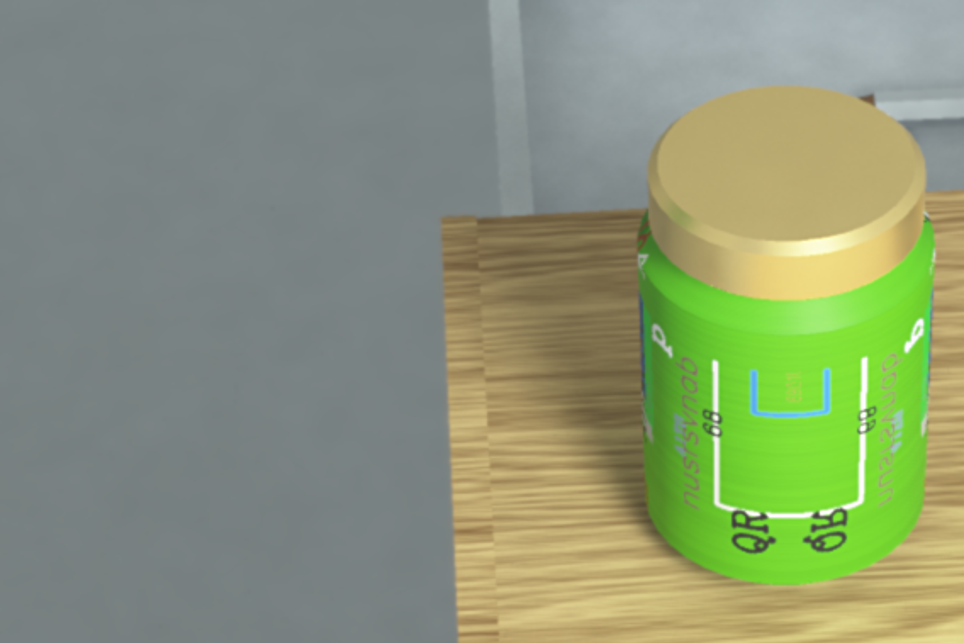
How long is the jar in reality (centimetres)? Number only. 10.5
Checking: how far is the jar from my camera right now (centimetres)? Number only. 71.4
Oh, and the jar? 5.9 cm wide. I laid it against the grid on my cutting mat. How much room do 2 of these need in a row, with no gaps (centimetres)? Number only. 11.8
